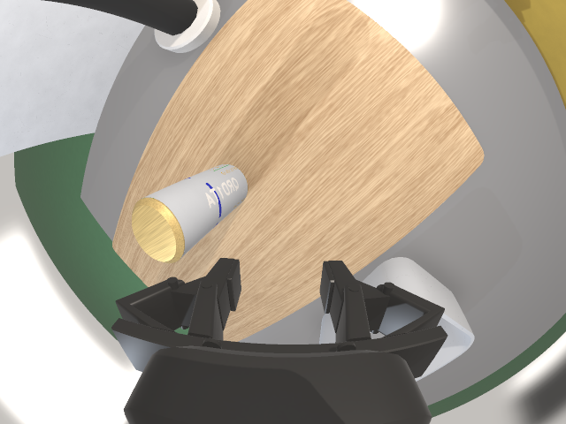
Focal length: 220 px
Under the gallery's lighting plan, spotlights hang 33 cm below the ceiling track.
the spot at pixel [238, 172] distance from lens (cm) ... 24
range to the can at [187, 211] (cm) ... 14
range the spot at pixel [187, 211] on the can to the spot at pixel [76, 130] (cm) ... 64
